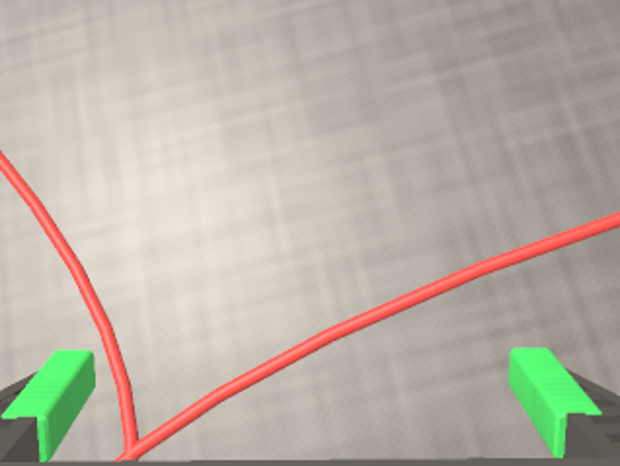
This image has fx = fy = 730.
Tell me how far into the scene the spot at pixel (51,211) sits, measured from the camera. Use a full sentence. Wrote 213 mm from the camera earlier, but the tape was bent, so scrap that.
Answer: The z-distance from the camera to the spot at pixel (51,211) is 197 mm.
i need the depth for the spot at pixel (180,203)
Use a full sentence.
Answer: The depth of the spot at pixel (180,203) is 193 mm.
